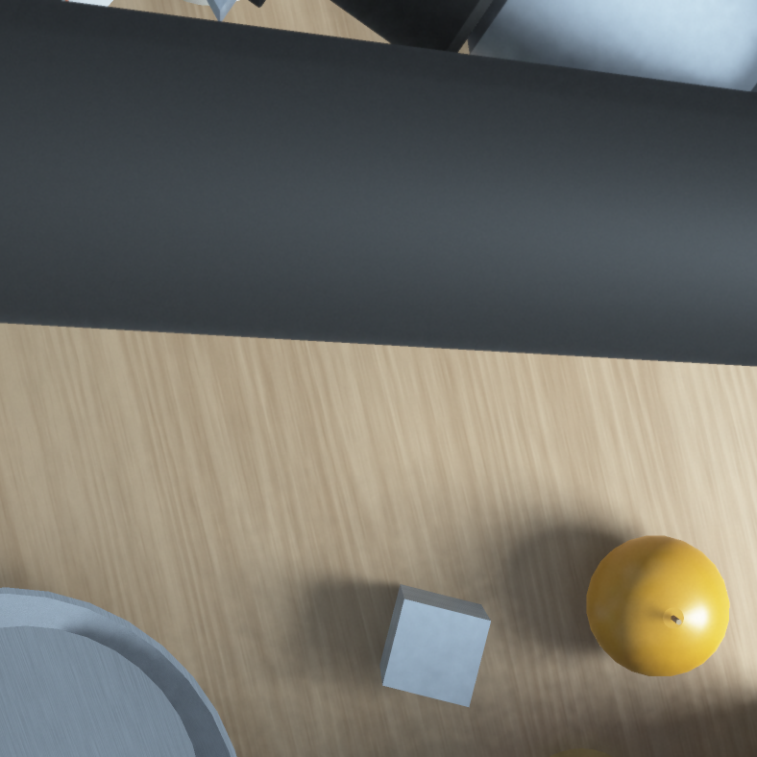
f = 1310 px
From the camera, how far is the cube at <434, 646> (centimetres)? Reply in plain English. In camera coordinates, the cube at <434, 646> has a depth of 64.4cm.
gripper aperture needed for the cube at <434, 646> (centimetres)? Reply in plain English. For the cube at <434, 646>, the width is 4.7cm.
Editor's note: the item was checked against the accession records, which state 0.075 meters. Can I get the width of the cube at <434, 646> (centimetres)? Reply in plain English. In reality, the cube at <434, 646> is 7.5cm wide.
